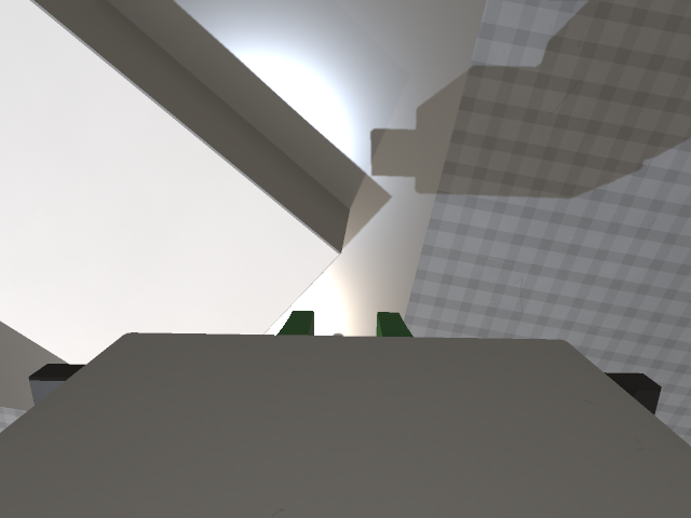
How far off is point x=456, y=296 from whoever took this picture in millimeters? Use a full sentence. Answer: In camera coordinates, point x=456, y=296 has a depth of 280 mm.
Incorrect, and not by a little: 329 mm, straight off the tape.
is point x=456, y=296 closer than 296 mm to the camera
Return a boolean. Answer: false
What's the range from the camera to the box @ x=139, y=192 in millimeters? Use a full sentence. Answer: The z-distance from the camera to the box @ x=139, y=192 is 214 mm.
